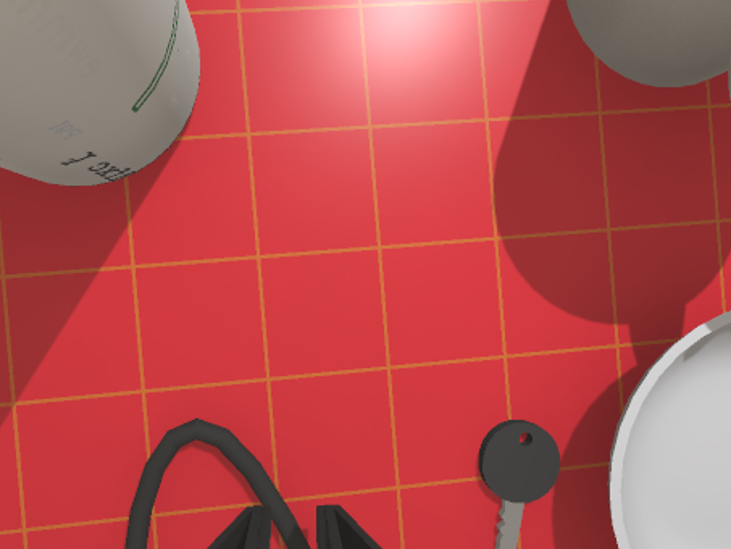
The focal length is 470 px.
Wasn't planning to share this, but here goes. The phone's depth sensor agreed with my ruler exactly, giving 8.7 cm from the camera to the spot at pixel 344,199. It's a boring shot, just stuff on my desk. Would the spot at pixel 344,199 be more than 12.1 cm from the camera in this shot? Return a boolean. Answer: False
